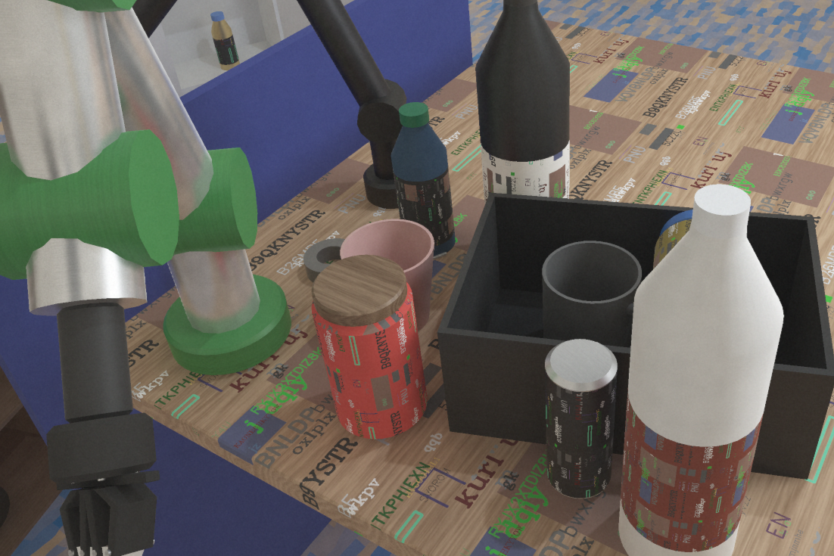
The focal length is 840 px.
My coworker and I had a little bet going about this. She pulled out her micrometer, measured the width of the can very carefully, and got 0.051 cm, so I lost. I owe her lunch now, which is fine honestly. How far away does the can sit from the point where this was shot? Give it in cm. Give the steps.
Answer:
0.051 cm can't be right, so I'll go by the picture.
Actual size ≈ 5.1 cm
Edges: (546, 418), (614, 418)
Apparent size = 614 - 546 = 68 px
Depth = focal length * actual size / apparent size = 840 * 5.1 / 68 = 63.0 cm
